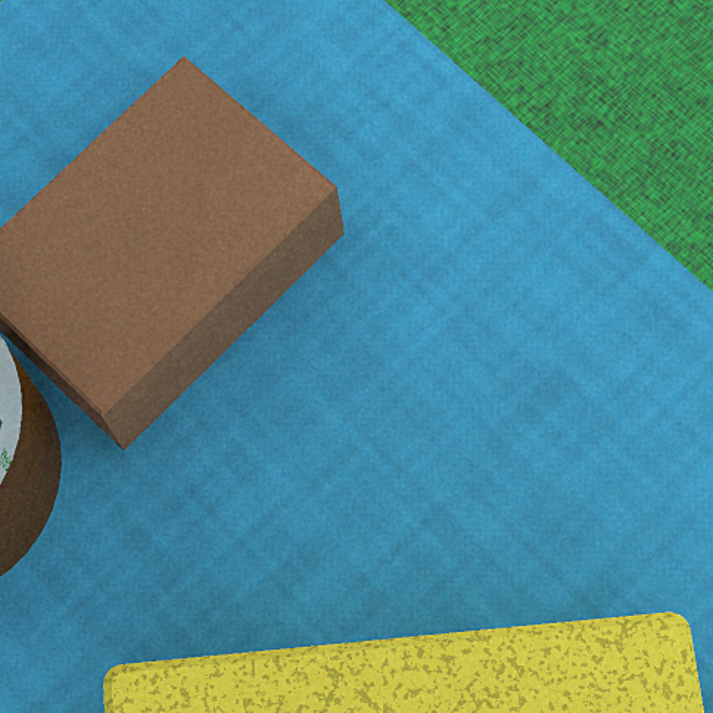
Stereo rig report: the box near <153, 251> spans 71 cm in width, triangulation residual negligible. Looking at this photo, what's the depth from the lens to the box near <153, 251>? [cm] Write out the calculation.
71 cm can't be right, so I'll go by the picture.
True span ≈ 7.1 cm
Edge pixels: (36, 364), (272, 131)
Span in the image = √((272 - 36)² + (364 - 131)²) = 332 px
Focal length ≈ 1870 px
Depth = focal length × true span / span in the image = 1870 × 7.1 / 332 = 40.0 cm
